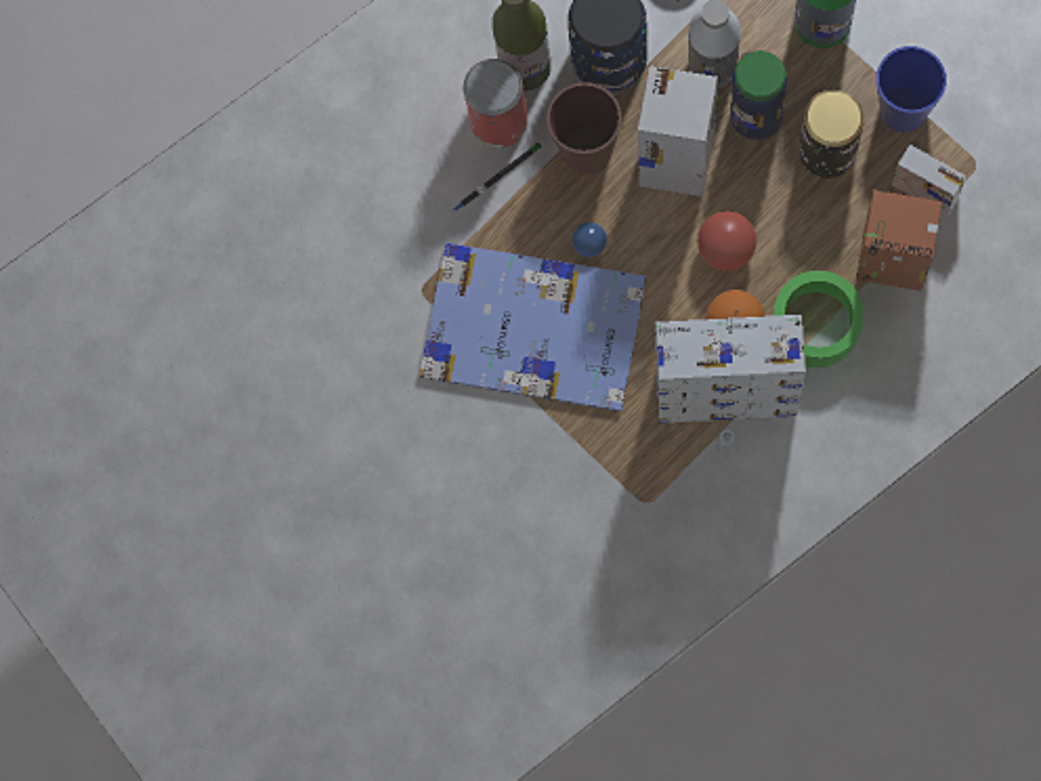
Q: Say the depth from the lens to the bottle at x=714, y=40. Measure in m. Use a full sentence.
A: The range from the camera to the bottle at x=714, y=40 is 2.89 meters.
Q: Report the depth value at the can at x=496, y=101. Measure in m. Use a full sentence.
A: The z-distance from the camera to the can at x=496, y=101 is 2.88 meters.
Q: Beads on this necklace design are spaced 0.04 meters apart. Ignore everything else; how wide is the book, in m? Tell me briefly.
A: In reality, the book is 0.16 meters wide.
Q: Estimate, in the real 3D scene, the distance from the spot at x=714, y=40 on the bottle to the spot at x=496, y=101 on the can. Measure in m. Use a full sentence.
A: From the spot at x=714, y=40 on the bottle to the spot at x=496, y=101 on the can it is 0.25 meters.
